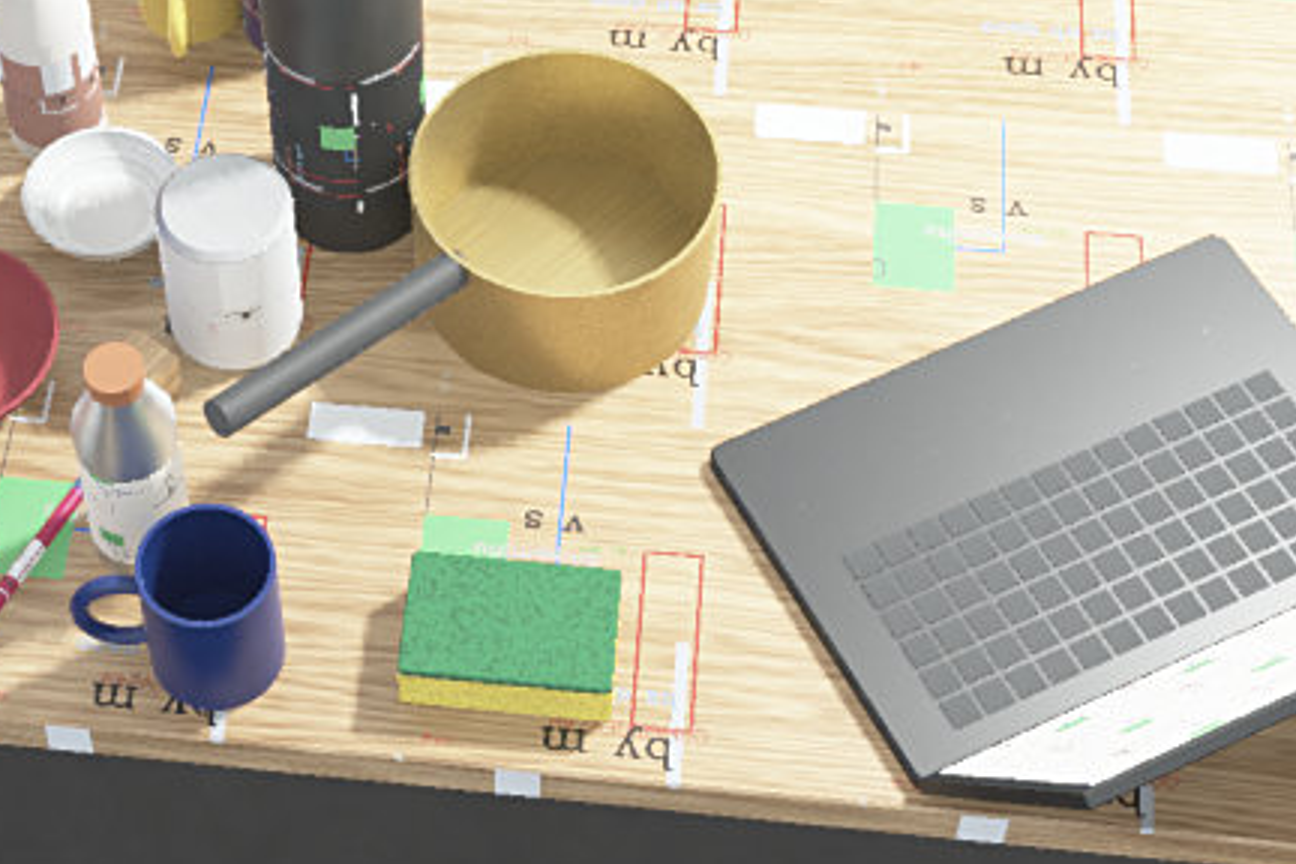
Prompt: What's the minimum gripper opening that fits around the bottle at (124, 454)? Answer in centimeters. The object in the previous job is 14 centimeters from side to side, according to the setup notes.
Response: 5

